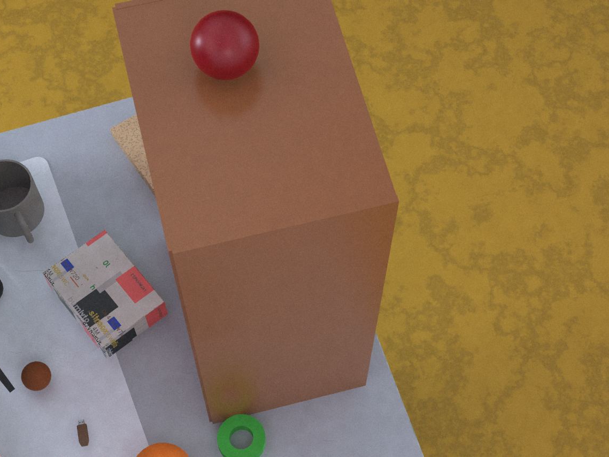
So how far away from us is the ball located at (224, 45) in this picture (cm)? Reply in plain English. 104.9 centimetres or so.
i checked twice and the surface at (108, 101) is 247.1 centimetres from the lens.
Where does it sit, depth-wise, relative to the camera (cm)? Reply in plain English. The depth is 247.1 centimetres.
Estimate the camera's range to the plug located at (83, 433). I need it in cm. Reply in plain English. Depth: 149.4 centimetres.
